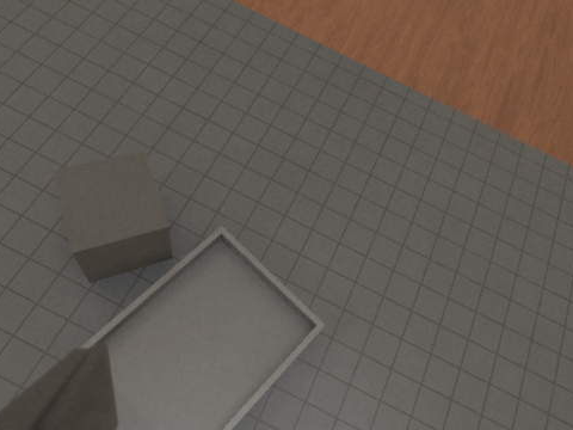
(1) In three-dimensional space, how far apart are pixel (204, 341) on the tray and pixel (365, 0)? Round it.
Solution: around 1.51 m
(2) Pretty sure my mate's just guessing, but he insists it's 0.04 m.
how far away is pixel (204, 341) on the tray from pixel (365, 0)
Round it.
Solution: around 1.51 m
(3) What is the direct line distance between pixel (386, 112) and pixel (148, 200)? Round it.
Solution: around 0.21 m
